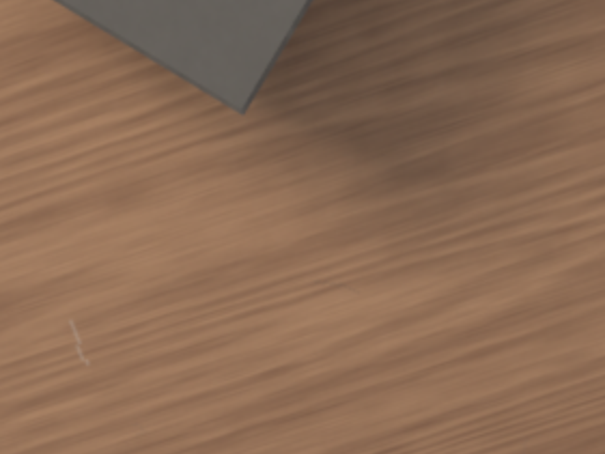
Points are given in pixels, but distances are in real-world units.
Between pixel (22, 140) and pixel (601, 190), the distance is 10.1 centimetres.
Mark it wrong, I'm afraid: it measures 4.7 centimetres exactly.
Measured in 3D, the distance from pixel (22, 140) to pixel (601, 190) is 4.7 centimetres.
